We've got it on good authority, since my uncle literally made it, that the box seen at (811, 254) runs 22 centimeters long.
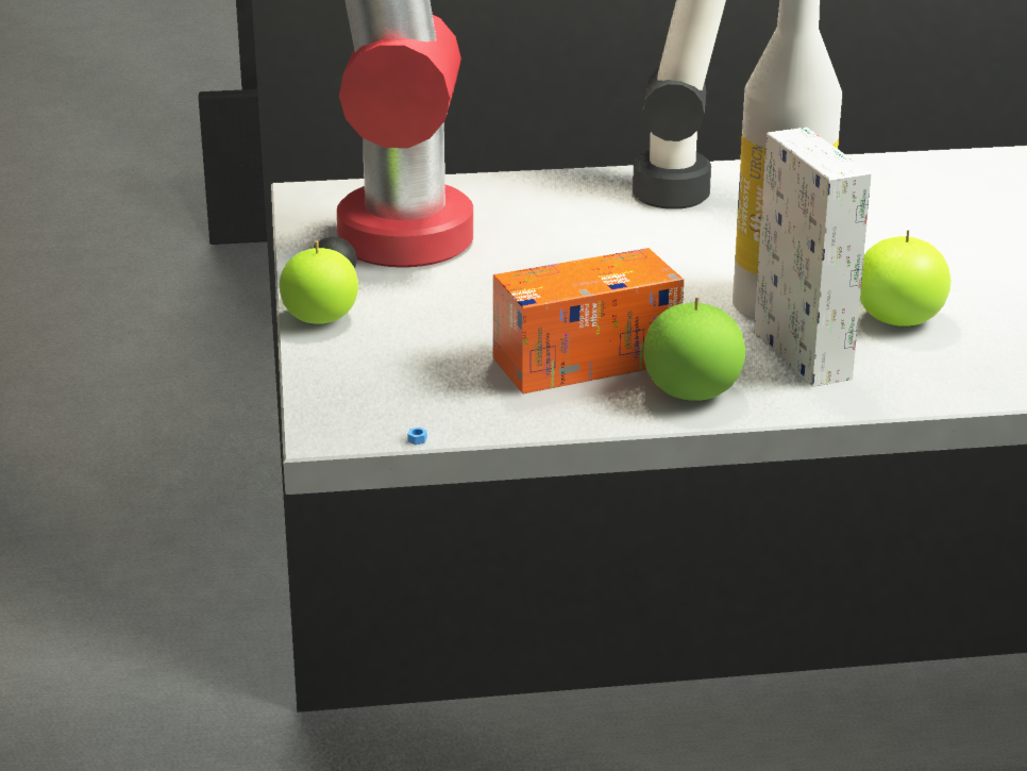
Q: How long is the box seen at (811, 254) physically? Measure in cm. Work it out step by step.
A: Physical size = 22.0 cm, as given
No estimate is needed, so the answer is 22.0 cm.
